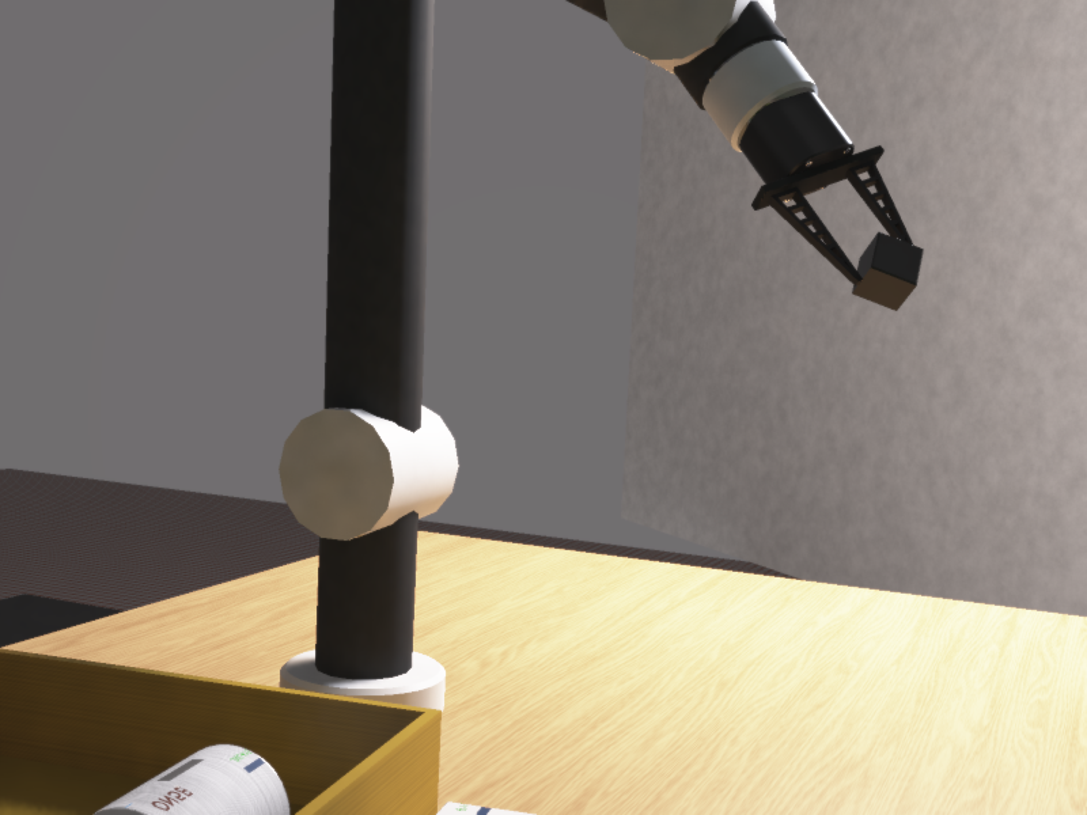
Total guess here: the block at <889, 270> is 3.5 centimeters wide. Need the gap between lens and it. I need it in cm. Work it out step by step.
True size ≈ 4.1 cm
Endpoints: (859, 260), (916, 282)
Size in the image = √((916 - 859)² + (282 - 260)²) = 61 px
Focal length ≈ 1360 px
Depth = focal length · true size / size in the image = 1360 · 4.1 / 61 = 91.4 cm
